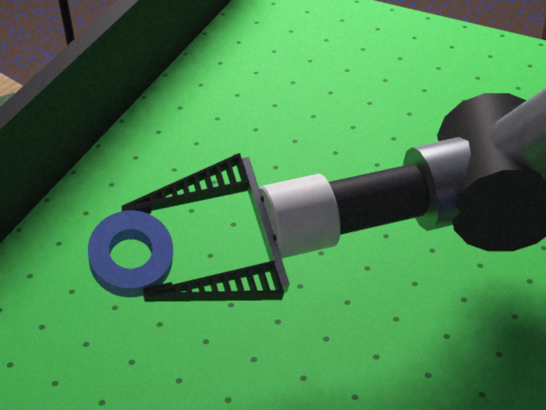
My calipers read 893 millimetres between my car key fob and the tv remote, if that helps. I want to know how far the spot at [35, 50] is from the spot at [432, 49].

around 1672 millimetres

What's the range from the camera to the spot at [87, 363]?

around 863 millimetres

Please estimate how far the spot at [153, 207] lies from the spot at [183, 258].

around 148 millimetres

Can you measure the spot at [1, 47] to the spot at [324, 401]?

around 2048 millimetres

